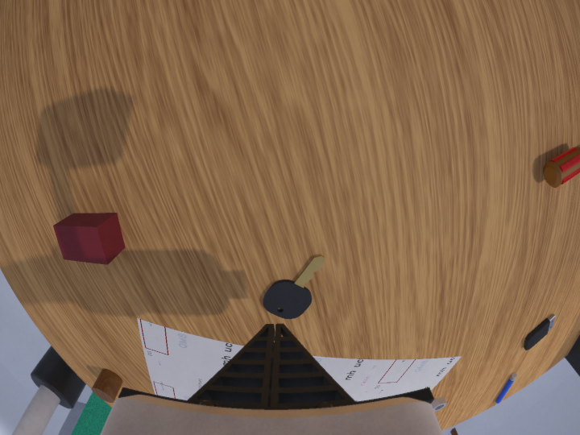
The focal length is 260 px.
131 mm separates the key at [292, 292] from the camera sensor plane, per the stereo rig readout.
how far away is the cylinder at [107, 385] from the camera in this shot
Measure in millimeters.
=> 156
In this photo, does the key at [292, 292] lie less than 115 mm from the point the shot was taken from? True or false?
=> false
